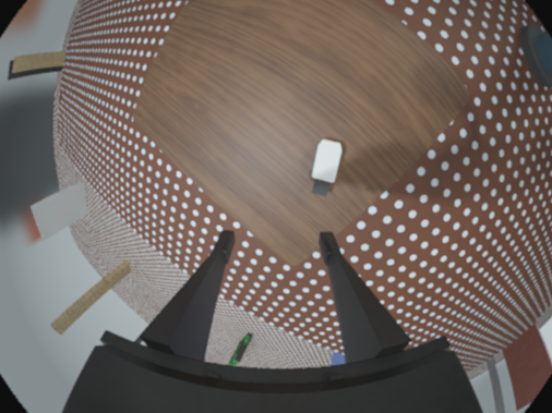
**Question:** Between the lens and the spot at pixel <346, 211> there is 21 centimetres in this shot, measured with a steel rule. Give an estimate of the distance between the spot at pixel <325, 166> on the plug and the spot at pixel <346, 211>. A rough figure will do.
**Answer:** 6 centimetres

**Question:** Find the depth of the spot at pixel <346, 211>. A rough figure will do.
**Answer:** 21 centimetres, as you mentioned.

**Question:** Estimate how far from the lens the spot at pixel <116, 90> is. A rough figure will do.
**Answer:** Depth: 24 centimetres.

